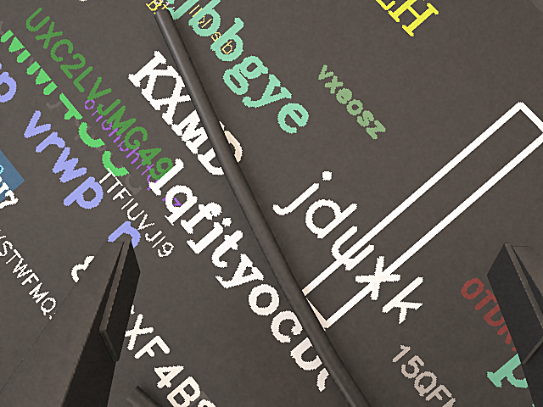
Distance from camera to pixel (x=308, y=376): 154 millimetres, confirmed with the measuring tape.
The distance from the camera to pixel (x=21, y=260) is 166 millimetres.
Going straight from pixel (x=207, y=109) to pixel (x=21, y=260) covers 84 millimetres.
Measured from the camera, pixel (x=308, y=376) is 154 millimetres away.
